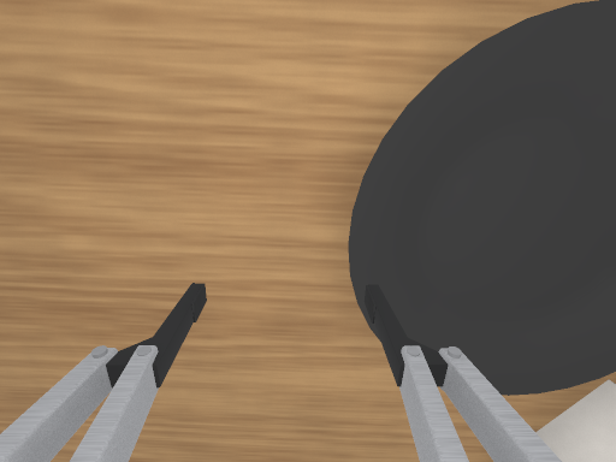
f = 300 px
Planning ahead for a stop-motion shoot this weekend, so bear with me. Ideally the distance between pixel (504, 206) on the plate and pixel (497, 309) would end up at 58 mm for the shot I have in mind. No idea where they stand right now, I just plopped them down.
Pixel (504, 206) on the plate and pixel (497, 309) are 80 mm apart.
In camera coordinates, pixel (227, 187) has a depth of 199 mm.
